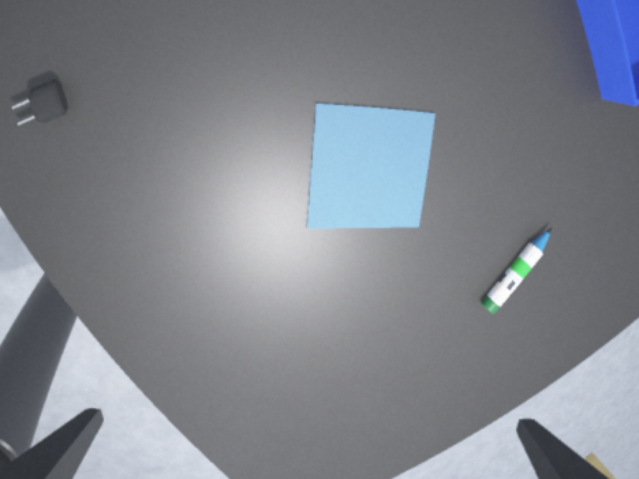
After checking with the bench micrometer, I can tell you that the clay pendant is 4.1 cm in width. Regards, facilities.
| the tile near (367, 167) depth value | 35 cm. |
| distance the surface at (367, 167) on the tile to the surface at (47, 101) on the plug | 25 cm. |
